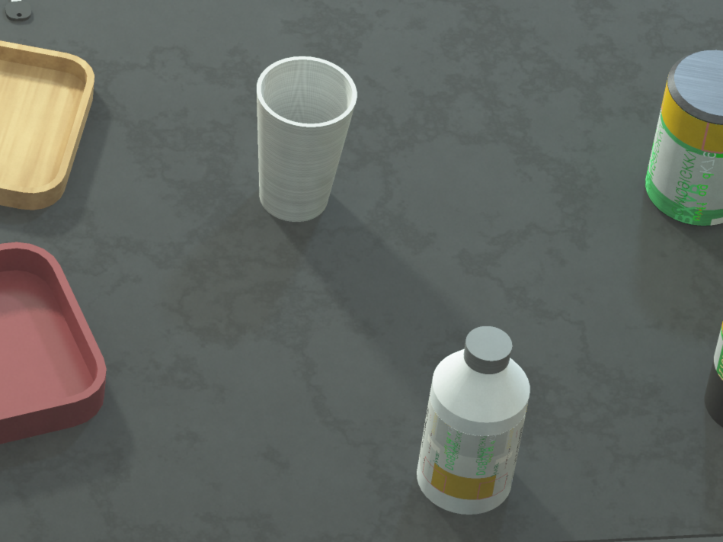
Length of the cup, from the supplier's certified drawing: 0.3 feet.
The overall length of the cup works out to 0.3 feet.
